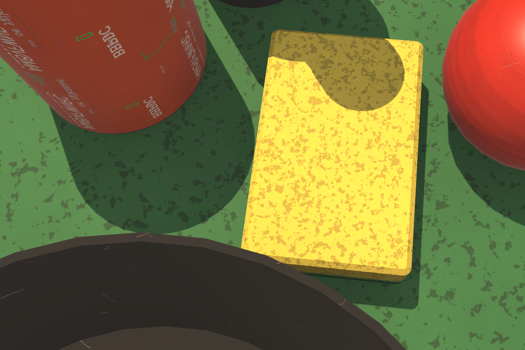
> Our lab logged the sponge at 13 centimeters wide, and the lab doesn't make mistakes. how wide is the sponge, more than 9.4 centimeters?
Yes.
